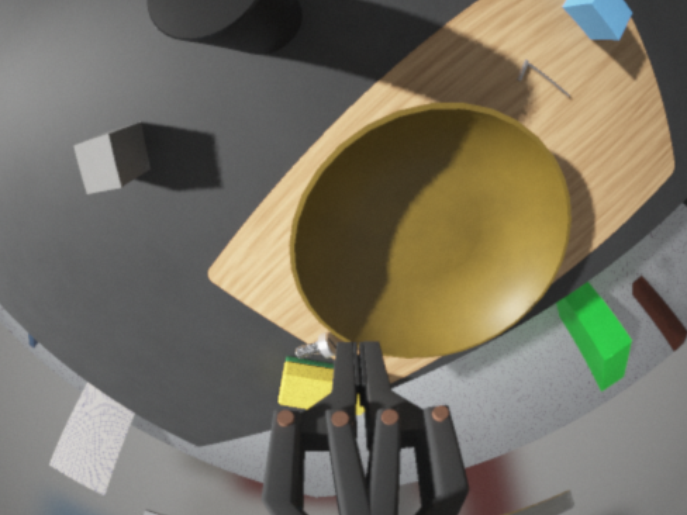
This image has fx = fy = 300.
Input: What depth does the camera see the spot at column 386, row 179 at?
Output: Approx. 177 millimetres.
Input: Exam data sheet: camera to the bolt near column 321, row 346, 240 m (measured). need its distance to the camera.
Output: About 244 millimetres, going by the photo. Is 240 m a typo?
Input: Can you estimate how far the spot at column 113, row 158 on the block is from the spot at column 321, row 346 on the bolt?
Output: Approx. 214 millimetres.
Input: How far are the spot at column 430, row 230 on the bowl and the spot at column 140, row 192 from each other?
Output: Approx. 217 millimetres.
